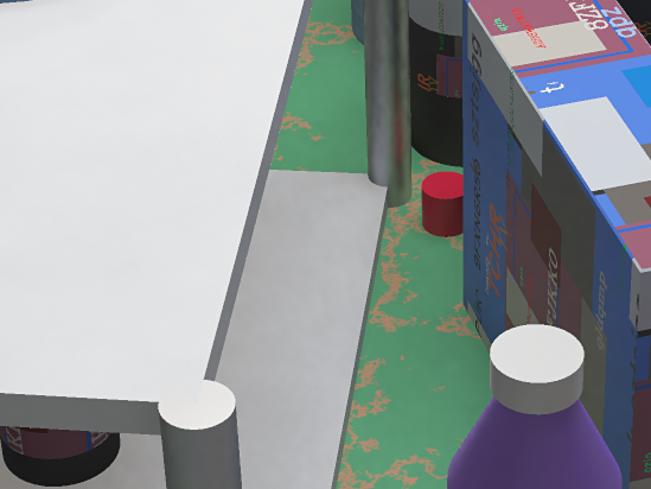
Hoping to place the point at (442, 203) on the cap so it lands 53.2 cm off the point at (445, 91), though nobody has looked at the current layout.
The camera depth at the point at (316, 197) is 112.2 cm.
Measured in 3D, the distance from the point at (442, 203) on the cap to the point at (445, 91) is 6.4 cm.
